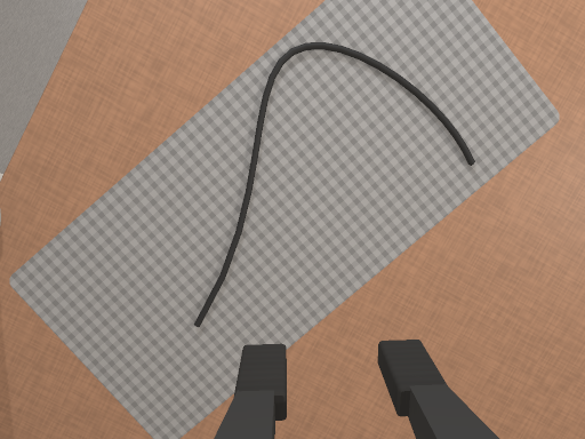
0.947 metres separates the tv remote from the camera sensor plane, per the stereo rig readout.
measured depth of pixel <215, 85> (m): 0.367
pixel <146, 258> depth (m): 0.378
